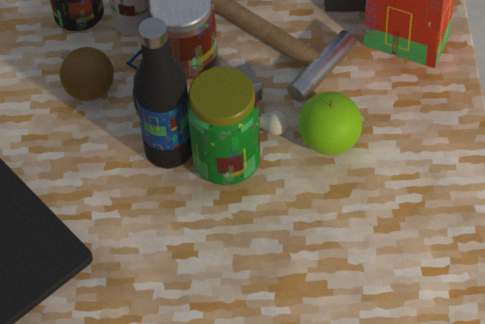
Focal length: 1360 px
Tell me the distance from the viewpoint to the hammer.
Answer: 1.73 m
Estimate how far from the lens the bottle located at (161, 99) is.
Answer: 1.53 m
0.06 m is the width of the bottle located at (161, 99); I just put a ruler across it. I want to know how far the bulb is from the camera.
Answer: 1.69 m
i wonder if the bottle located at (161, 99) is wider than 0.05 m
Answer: yes
